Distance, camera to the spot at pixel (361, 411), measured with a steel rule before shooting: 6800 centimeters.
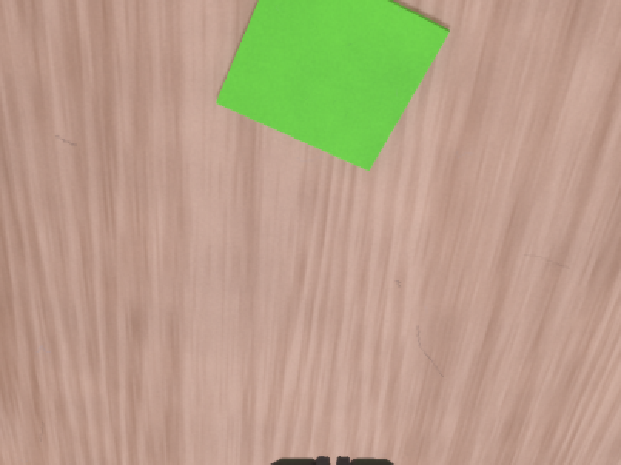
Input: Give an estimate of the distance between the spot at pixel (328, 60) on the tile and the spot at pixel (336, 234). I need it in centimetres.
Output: About 5.6 centimeters
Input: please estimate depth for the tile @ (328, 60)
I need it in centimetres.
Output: About 19.1 centimeters
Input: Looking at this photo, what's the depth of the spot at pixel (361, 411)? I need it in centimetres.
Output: 6800 centimeters can't be right. It looks like about 27 centimeters.
